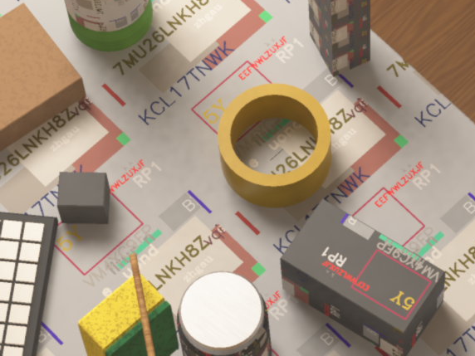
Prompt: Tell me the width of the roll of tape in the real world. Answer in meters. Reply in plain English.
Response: 0.1 meters

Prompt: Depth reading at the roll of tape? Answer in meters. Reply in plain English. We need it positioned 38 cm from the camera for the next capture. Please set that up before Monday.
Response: Roughly 2.21 meters.

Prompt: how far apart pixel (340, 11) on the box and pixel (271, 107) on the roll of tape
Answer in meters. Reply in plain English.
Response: I'd say 0.12 meters.

